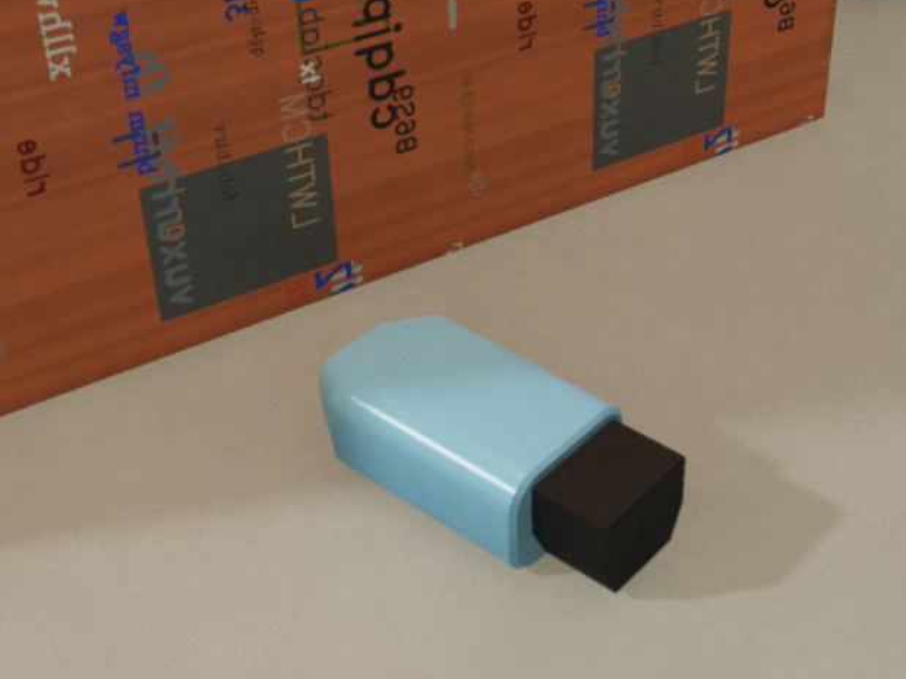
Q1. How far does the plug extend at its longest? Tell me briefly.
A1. around 44 mm

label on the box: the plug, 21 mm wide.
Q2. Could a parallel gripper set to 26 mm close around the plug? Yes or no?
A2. yes

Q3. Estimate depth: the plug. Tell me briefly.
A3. The camera is 164 mm from the plug.

